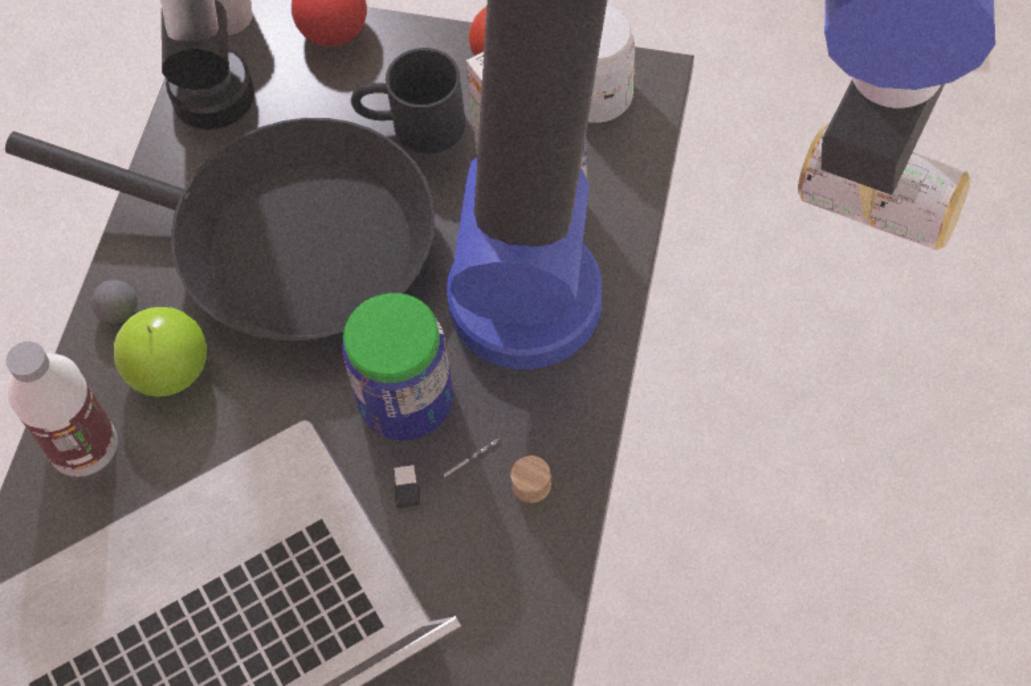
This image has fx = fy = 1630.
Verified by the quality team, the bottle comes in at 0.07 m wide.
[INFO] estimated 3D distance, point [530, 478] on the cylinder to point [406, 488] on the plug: 0.13 m.
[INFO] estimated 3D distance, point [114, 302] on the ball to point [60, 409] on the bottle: 0.2 m.
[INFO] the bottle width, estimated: 0.07 m.
